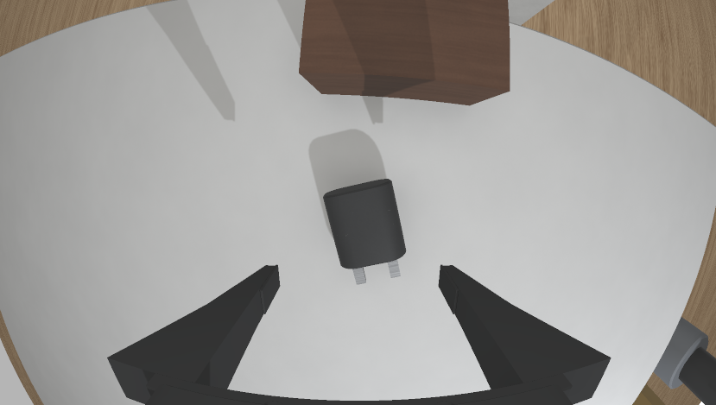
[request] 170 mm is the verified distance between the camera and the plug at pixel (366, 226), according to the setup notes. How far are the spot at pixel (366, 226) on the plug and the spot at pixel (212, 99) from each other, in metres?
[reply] 0.134m.
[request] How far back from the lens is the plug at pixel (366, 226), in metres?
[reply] 0.17m.
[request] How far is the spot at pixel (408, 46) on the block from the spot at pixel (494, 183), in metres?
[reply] 0.111m.
